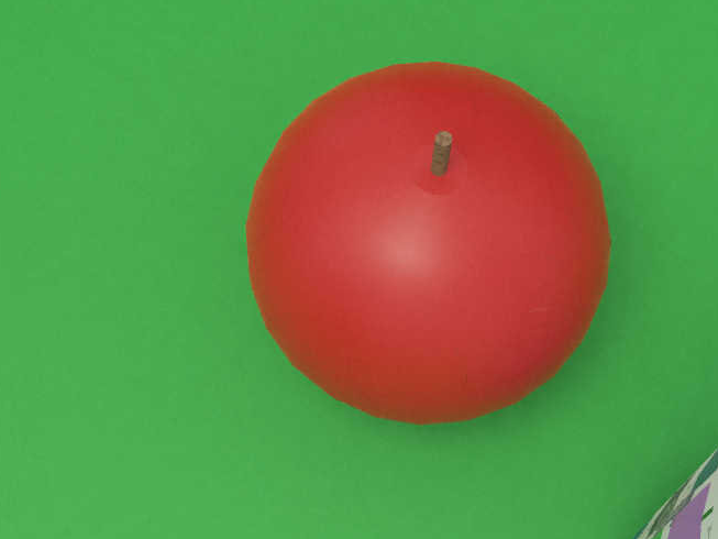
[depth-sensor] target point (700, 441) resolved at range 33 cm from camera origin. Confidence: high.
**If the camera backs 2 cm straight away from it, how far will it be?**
35 cm

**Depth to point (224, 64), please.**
36.5 cm

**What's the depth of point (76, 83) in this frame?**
36.2 cm

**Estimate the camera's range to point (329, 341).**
28.2 cm

